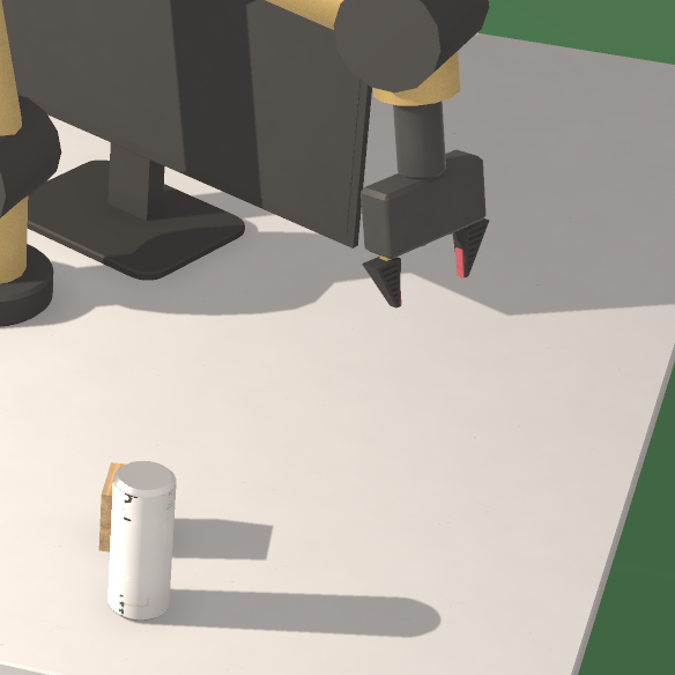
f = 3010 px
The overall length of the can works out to 14 cm.
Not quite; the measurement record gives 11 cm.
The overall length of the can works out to 11 cm.
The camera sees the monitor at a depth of 240 cm.
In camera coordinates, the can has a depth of 198 cm.
